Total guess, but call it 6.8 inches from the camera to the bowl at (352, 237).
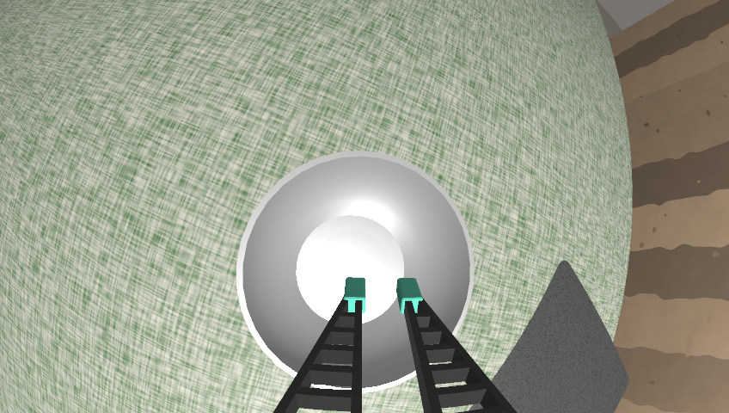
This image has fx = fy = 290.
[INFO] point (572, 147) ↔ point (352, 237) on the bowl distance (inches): 10.3
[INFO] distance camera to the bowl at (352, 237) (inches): 6.6
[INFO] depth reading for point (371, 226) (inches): 6.8
